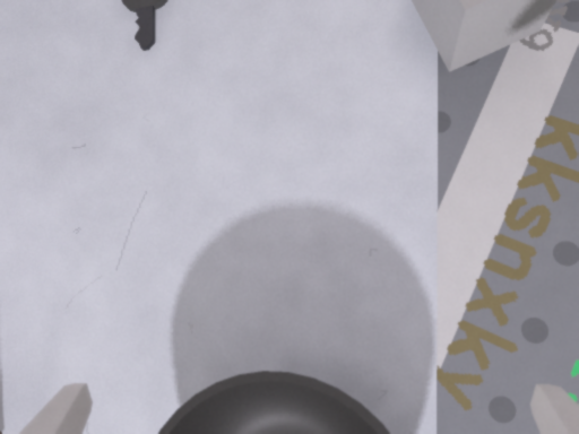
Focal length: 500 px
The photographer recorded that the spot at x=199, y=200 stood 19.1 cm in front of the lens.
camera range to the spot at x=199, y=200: 19.1 cm.
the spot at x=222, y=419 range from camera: 16.3 cm.
